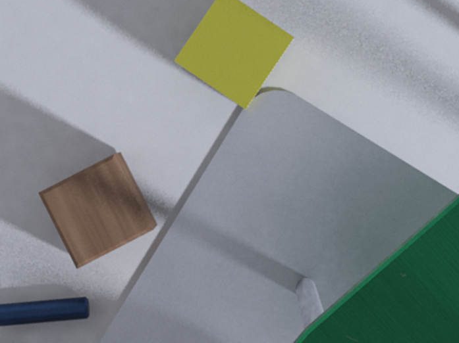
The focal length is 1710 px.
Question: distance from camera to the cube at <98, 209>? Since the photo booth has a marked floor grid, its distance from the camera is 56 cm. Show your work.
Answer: Depth ~ 56.0 cm, as given
No estimate is needed, so the answer is 56.0 cm.
